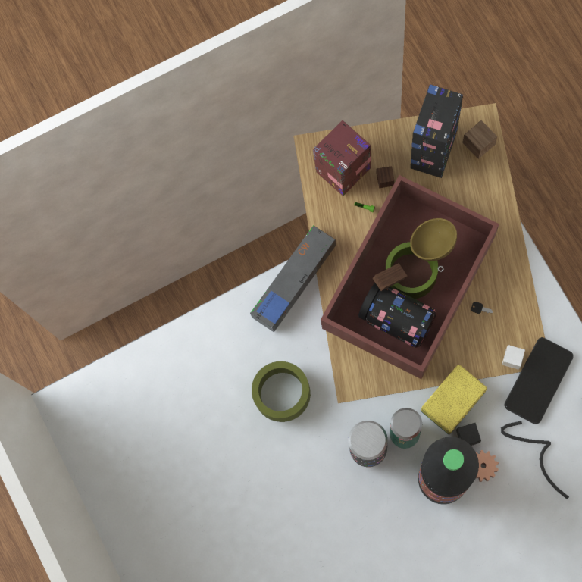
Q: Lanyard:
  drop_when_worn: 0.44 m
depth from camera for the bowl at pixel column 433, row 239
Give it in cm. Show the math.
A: Actual size: about 8.4 cm
Endpoints: (417, 256), (450, 223)
Size in the image = sqrt((450 - 417)^2 + (256 - 223)^2) = 47 px
Focal length: about 1220 px
Distance from the camera = focal length * actual size / size in the image = 1220 * 8.4 / 47 = 218.0 cm
